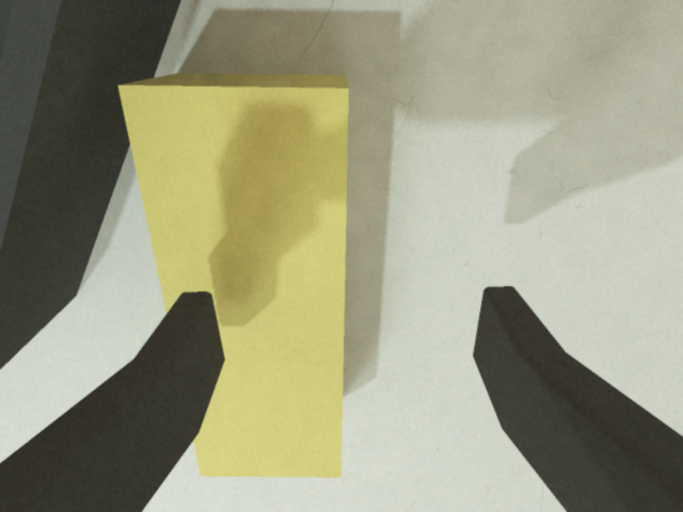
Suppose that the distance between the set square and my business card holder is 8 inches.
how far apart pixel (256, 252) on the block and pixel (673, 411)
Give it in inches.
8.1
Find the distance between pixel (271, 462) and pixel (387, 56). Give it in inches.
5.6
